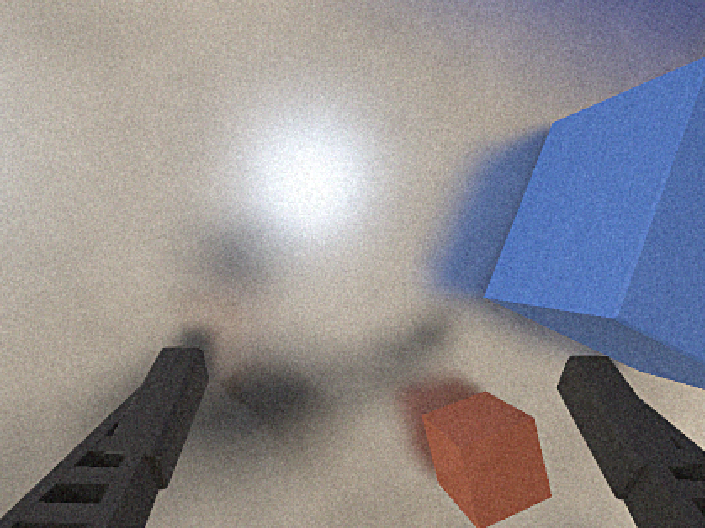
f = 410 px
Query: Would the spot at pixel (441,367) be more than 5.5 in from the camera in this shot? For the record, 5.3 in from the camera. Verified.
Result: No
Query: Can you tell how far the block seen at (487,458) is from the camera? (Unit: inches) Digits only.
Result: 4.4
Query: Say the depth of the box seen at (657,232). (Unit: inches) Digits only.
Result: 3.6
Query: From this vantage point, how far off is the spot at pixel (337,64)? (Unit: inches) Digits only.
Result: 4.9
